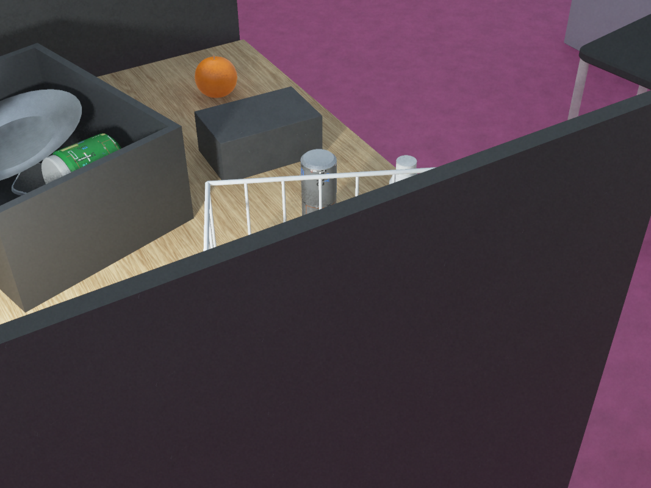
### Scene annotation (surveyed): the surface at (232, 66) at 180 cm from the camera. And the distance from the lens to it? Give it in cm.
180 cm

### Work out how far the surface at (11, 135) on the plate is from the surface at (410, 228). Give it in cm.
approximately 93.9 cm

